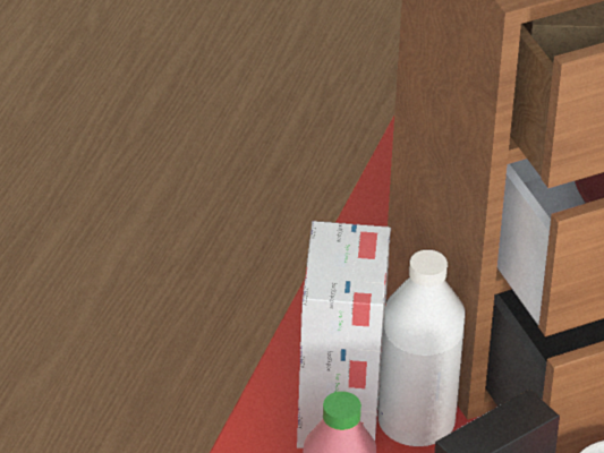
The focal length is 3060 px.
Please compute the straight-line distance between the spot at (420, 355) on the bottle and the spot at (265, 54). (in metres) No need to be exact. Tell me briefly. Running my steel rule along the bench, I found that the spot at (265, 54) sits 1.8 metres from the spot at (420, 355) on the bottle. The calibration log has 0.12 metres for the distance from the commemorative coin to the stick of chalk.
No need to estimate: it's 1.8 metres.
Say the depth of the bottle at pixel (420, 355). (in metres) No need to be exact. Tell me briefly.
Depth: 2.7 metres.
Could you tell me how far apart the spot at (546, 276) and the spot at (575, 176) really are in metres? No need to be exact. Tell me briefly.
Straight line: 0.1 metres.
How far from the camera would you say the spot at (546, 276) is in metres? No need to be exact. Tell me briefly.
The depth is 2.6 metres.
